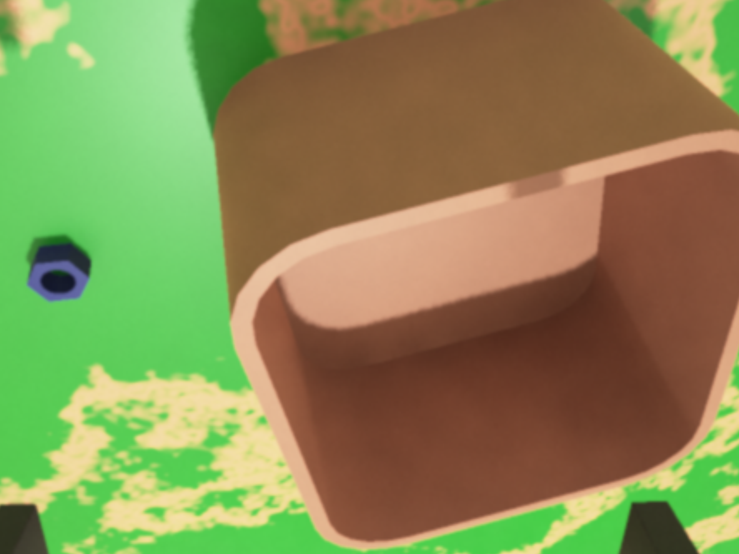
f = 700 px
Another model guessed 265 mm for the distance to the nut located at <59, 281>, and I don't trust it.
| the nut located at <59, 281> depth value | 216 mm |
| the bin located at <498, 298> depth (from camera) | 267 mm |
